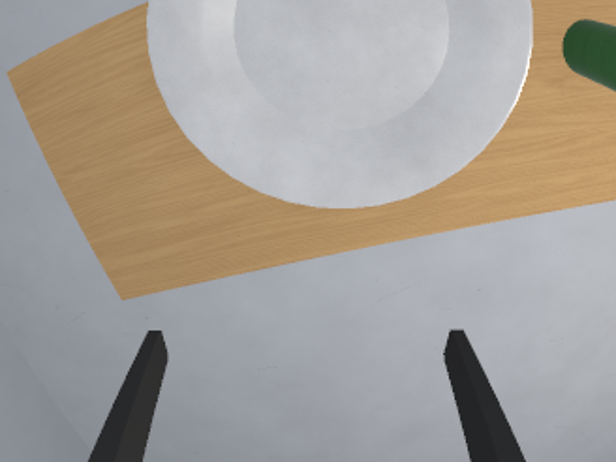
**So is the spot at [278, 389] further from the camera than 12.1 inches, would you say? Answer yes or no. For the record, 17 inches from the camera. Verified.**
yes

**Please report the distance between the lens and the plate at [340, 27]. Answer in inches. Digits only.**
10.3

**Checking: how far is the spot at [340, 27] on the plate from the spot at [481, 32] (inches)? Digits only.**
3.4

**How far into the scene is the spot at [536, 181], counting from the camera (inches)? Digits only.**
12.4

